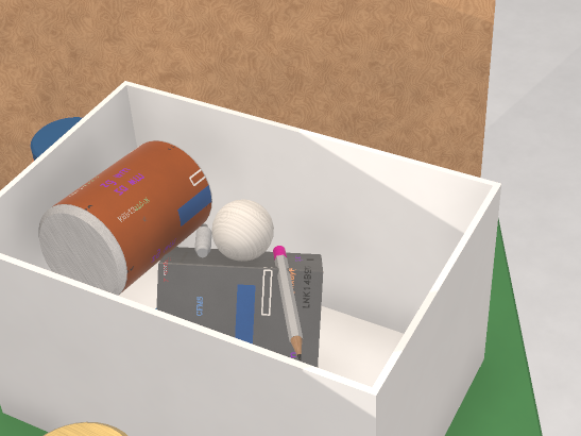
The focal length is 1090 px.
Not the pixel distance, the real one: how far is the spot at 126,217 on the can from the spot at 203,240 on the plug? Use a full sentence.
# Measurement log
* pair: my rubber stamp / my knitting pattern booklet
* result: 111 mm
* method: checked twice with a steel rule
Going straight from the spot at 126,217 on the can to the spot at 203,240 on the plug covers 65 mm.
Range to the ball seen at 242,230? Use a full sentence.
The ball seen at 242,230 is at a depth of 733 mm.
